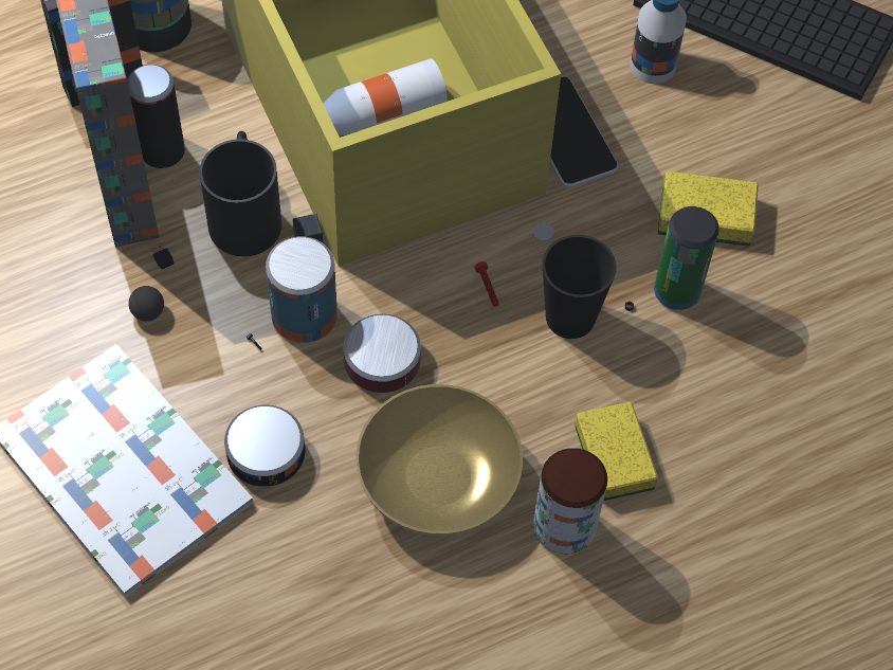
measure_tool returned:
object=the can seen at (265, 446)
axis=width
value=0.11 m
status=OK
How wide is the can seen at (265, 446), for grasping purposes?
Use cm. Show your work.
Actual size = 11.0 cm (given)
No estimate is needed, so the answer is 11.0 cm.
